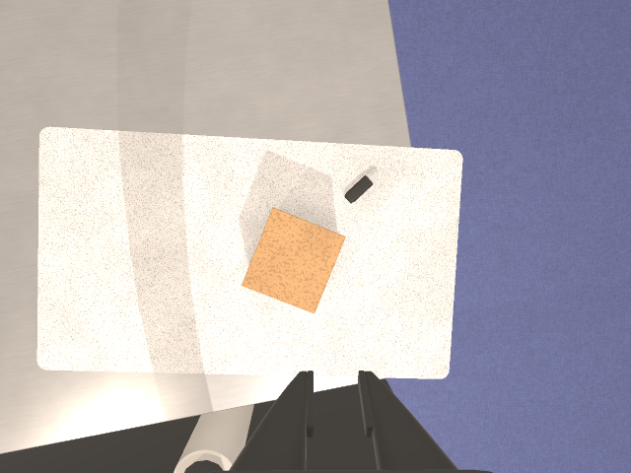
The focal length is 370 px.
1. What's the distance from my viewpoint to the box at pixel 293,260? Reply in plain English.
About 44 centimeters.
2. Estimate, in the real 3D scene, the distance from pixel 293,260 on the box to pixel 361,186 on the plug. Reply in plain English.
About 16 centimeters, straight-line.
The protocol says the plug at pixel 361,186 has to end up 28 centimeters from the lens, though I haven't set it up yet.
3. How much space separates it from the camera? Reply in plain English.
Its depth is about 52 centimeters.
